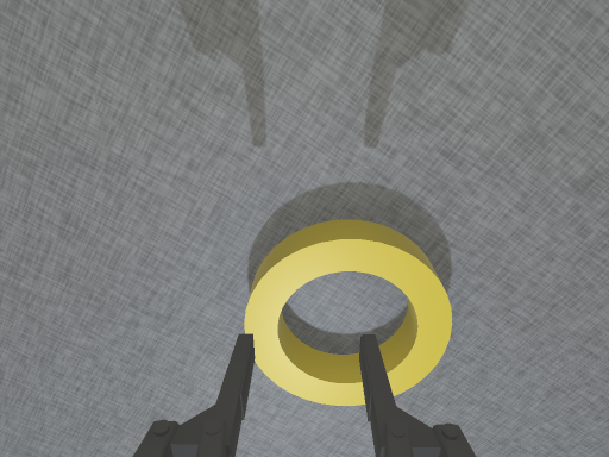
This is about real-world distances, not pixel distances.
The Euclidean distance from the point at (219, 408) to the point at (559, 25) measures 20.7 centimeters.
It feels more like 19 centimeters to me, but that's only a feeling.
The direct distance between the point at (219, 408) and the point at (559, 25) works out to 20.7 centimeters.
